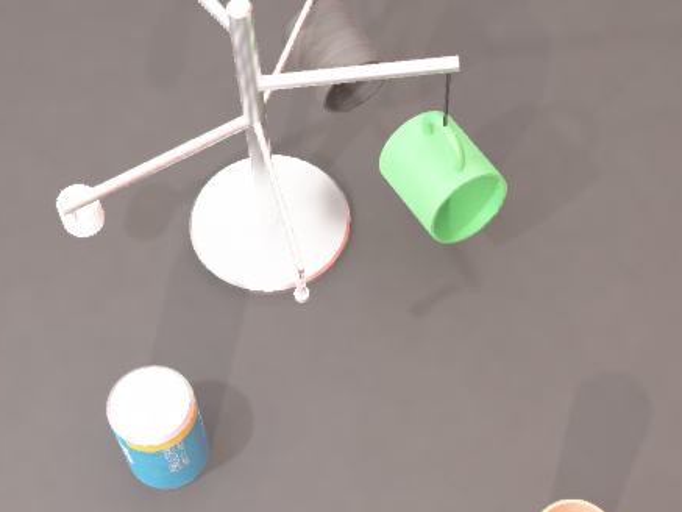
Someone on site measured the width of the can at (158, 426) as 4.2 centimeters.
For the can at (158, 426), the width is 4.2 centimeters.
